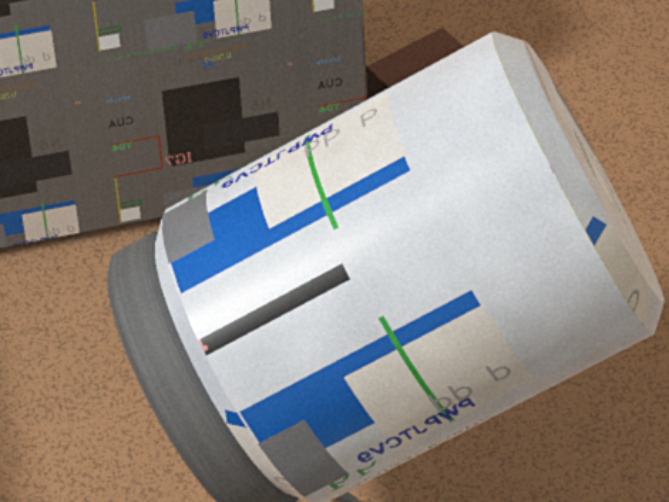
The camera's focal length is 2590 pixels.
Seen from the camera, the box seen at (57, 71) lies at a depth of 79.5 centimeters.
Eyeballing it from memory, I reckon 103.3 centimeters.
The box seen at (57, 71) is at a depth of 79.5 centimeters.
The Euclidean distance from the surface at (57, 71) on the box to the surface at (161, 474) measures 12.8 centimeters.
